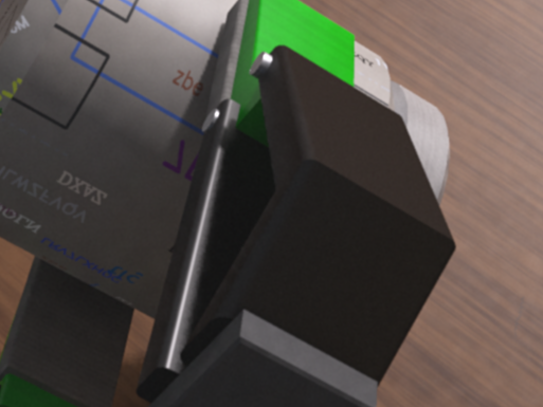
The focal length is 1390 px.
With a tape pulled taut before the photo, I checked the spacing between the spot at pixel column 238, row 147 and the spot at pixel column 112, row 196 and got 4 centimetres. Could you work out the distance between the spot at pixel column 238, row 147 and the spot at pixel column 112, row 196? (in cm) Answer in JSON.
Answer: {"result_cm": 4}
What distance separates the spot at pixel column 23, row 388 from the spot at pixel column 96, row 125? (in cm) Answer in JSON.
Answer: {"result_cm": 5.3}
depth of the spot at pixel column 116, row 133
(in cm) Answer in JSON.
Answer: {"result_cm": 22.4}
